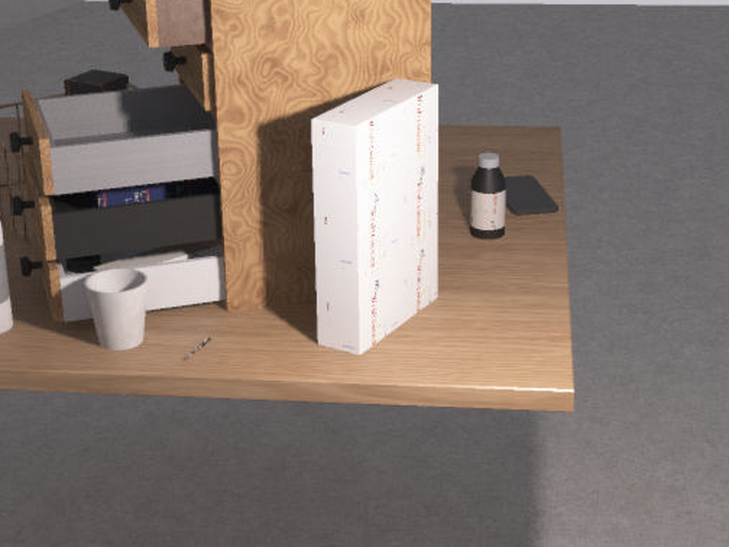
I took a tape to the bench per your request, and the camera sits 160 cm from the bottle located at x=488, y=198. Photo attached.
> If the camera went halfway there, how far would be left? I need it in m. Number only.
0.8
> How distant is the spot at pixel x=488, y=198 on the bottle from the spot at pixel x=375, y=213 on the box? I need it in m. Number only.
0.29
